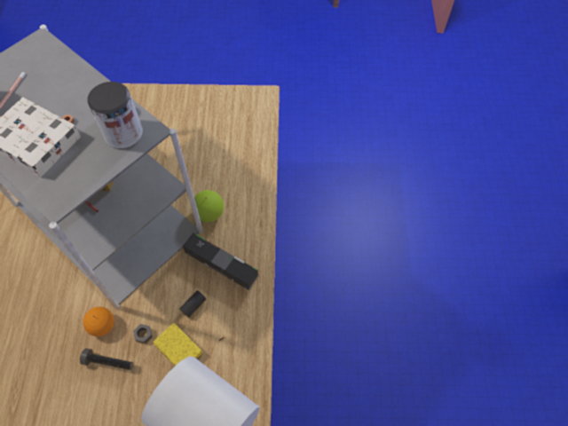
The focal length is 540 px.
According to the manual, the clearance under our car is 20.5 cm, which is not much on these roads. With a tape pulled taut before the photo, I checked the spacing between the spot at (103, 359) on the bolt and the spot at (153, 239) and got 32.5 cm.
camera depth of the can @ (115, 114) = 94.6 cm.
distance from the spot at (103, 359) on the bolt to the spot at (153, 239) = 32.5 cm.
